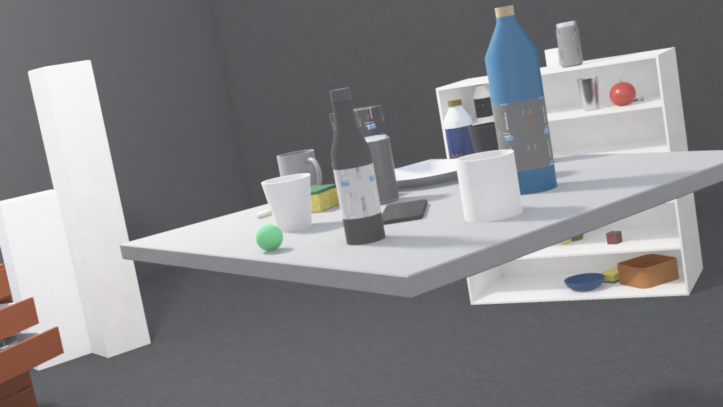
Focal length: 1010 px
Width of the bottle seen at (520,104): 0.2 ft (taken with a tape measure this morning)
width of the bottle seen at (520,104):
0.2 ft.
